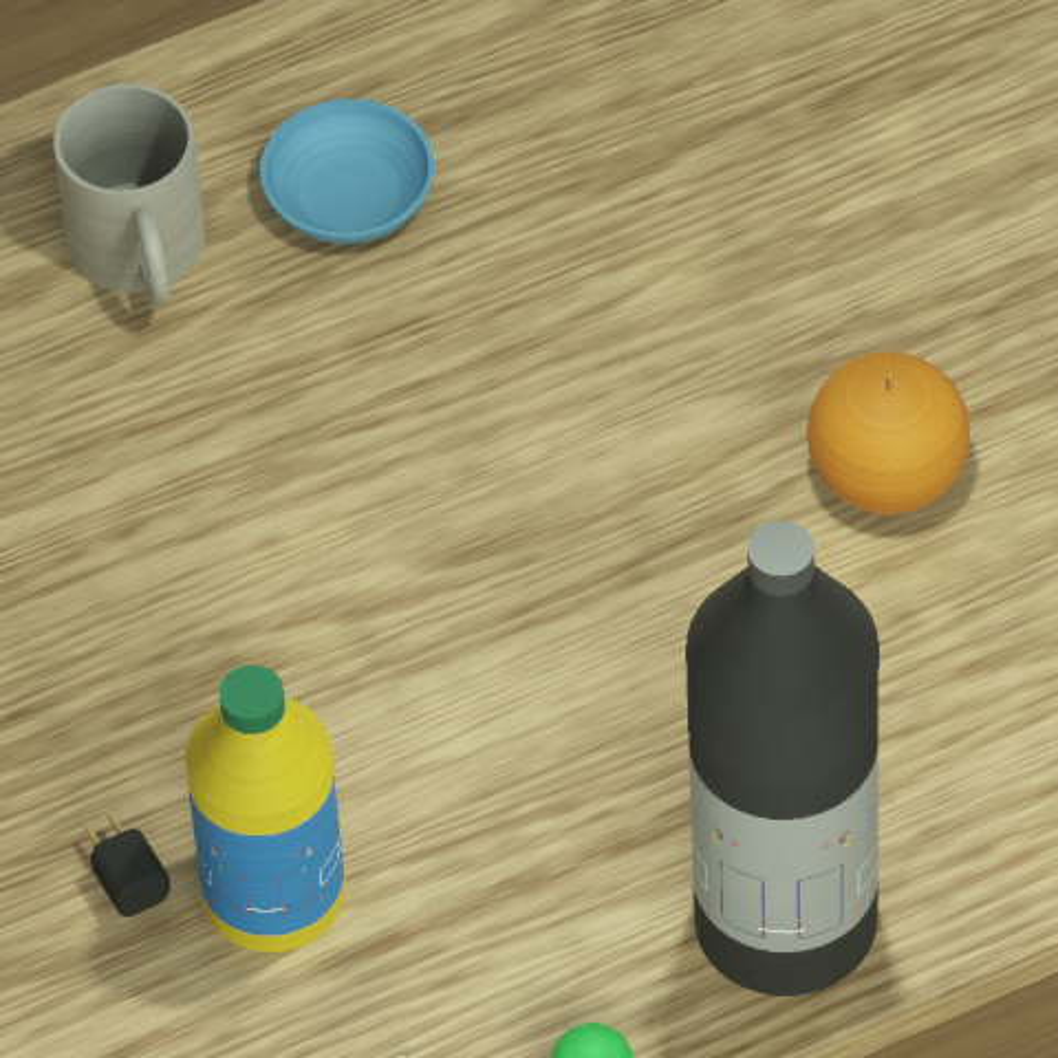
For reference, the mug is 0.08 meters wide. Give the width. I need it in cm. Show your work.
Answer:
Real size = 8.0 cm, as given
No estimate is needed, so the answer is 8.0 cm.
